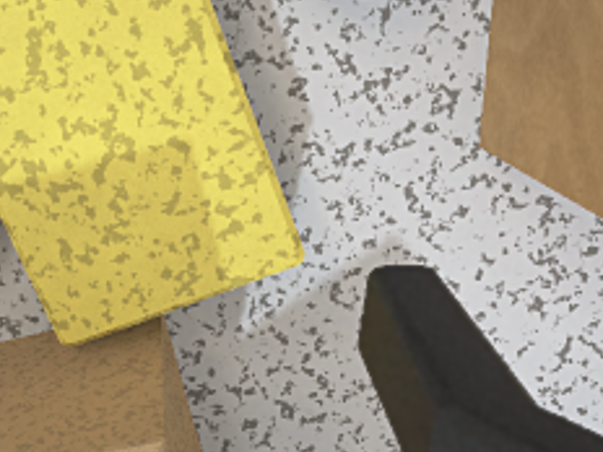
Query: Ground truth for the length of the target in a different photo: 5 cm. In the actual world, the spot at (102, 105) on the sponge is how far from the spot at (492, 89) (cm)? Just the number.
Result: 10.5
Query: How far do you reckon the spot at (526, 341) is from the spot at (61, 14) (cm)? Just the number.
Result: 16.9
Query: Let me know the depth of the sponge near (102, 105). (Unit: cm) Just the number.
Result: 20.2
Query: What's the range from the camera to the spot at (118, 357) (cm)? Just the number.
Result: 22.1
